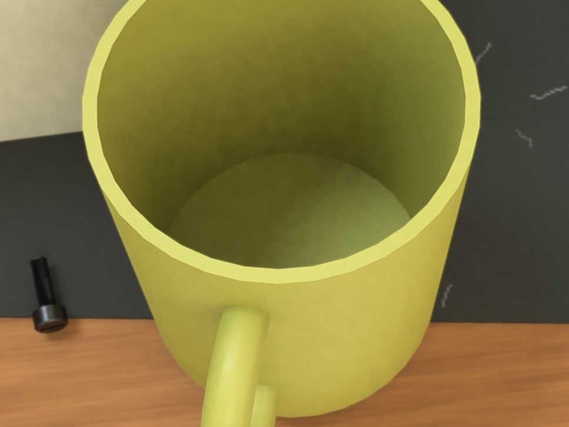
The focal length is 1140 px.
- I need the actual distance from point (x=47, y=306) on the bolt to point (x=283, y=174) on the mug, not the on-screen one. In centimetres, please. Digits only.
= 7.8
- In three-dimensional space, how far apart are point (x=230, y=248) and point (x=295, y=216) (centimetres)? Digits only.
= 2.1
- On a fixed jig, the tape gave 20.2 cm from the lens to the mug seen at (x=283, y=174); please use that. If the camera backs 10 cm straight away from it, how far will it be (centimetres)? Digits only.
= 30.2
